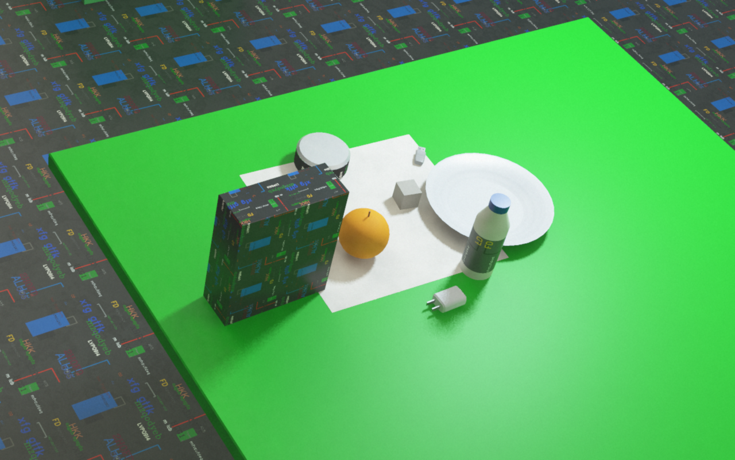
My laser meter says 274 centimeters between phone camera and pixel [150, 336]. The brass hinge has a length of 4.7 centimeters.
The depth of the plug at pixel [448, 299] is 178 centimeters.
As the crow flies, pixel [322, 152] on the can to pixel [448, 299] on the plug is 32 centimeters.
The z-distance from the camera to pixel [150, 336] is 274 centimeters.
